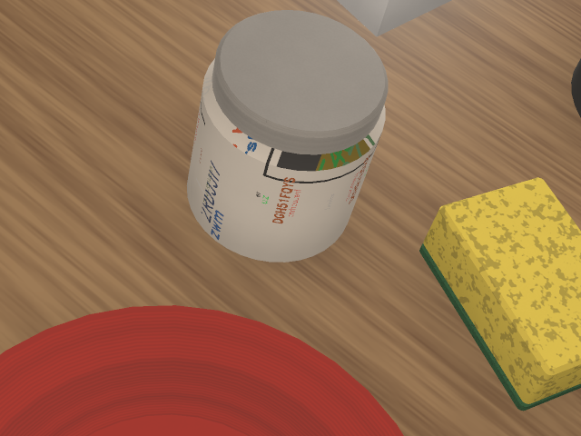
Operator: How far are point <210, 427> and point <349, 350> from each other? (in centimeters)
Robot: 8
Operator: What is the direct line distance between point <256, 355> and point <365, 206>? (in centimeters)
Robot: 11.8
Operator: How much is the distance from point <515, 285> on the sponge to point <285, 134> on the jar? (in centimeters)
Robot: 13.3
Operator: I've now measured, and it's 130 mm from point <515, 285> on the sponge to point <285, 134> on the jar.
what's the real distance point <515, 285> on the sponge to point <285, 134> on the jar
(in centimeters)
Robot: 13
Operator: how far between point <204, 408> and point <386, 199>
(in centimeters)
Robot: 15.7
